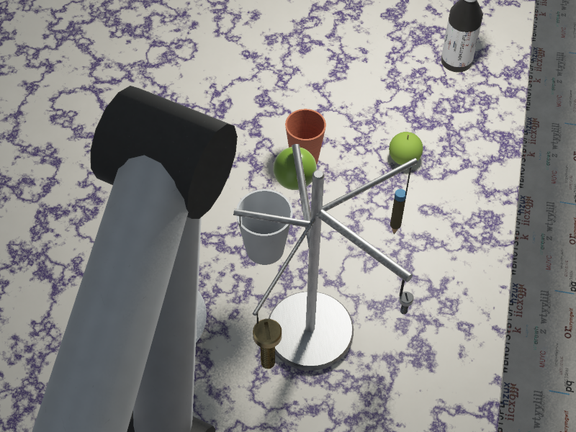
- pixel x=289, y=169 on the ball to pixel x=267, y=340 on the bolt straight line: 0.32 metres
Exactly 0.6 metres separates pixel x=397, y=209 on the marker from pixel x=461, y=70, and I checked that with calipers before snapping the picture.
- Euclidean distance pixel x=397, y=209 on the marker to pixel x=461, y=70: 0.6 metres
